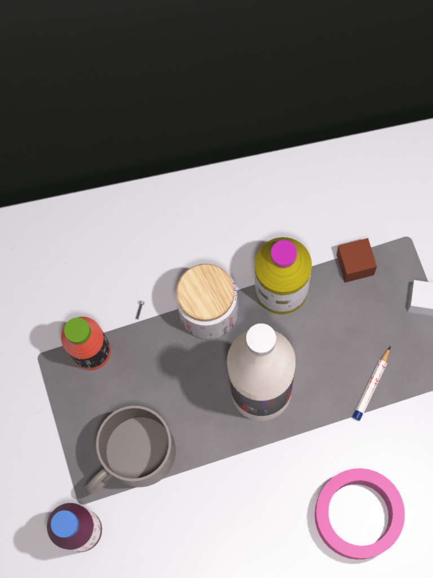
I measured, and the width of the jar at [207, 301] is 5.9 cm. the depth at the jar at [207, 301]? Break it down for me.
Physical size ≈ 5.9 cm, as given
Edges: (176, 303), (237, 298)
Size in pixels = √((237 − 176)² + (303 − 298)²) = 61 px
Focal length ≈ 1120 px
Distance from the camera = focal length × physical size ÷ size in pixels = 1120 × 5.9 ÷ 61 = 108.3 cm
